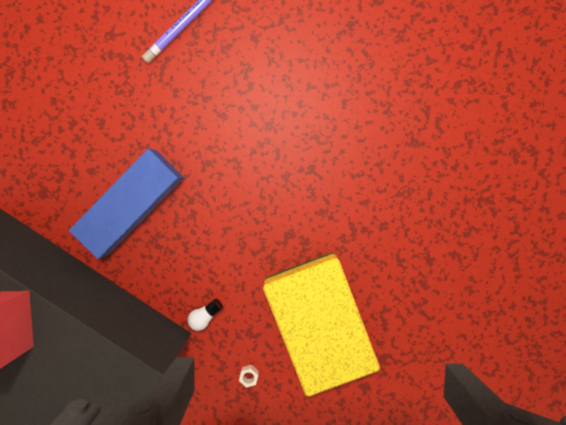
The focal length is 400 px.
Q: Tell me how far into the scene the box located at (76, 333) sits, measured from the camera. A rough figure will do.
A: 29 cm.
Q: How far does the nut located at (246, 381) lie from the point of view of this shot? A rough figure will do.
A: 37 cm.
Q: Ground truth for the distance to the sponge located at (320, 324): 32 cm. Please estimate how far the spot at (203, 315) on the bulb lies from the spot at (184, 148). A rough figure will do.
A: 14 cm.
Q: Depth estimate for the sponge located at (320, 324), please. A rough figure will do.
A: 32 cm.
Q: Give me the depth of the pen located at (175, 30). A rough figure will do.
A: 32 cm.
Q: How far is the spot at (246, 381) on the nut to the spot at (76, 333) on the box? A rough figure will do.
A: 15 cm.
